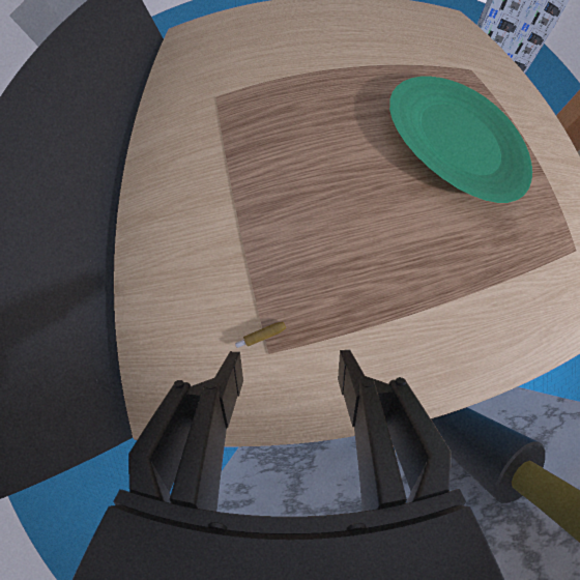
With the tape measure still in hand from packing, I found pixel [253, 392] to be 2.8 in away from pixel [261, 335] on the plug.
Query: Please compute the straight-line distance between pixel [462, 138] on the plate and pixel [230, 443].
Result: about 21.7 in
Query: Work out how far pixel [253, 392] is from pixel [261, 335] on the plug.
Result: 2.8 in
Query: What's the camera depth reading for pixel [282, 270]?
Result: about 12 in
